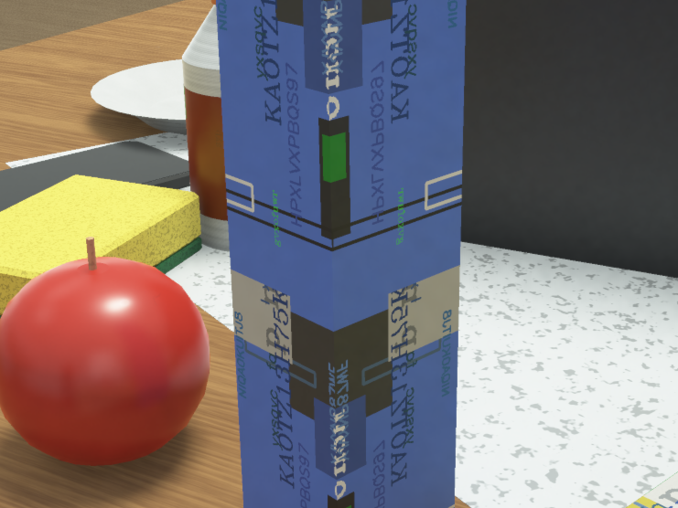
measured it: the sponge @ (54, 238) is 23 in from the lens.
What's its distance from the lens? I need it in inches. 23 in.
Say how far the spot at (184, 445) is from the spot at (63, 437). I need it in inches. 2.3 in.
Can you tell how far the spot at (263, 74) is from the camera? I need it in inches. 12.9 in.
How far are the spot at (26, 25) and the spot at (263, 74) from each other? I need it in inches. 216 in.
